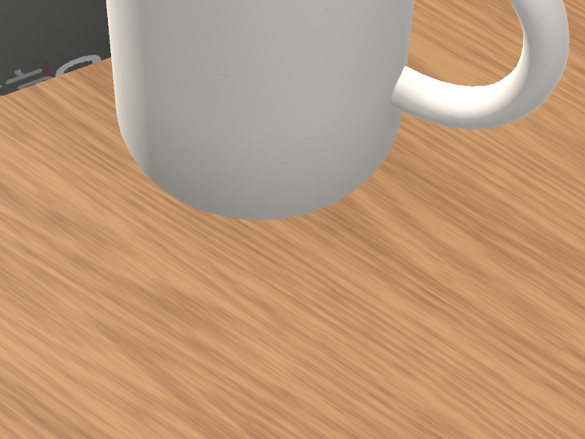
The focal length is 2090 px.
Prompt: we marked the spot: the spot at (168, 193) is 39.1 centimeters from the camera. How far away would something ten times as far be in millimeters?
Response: 3910

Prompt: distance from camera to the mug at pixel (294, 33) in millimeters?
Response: 340

